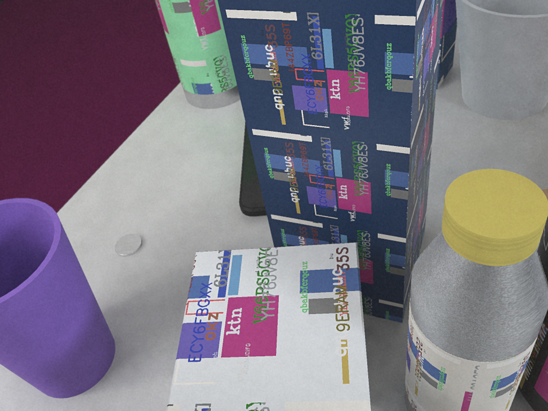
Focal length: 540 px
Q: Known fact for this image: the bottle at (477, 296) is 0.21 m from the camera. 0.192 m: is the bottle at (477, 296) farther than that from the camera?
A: Yes.
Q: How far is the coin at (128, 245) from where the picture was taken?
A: 0.445 m.
